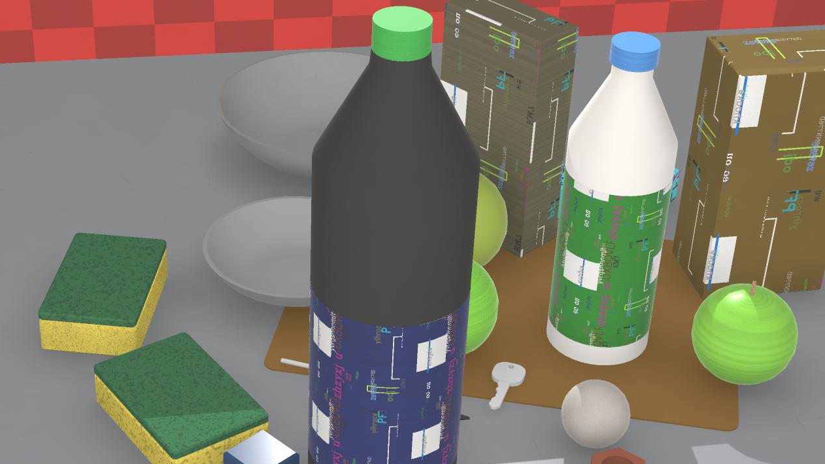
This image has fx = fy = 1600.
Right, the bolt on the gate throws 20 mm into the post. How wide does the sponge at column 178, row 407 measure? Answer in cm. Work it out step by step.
Distance from the camera ≈ 99.8 cm
Edge pixels: (132, 442), (219, 365)
Size in the image = sqrt((219 - 132)^2 + (442 - 365)^2) = 116 px
True size = distance from the camera * size in the image / focal length = 99.8 * 116 / 1600 = 7.2 cm
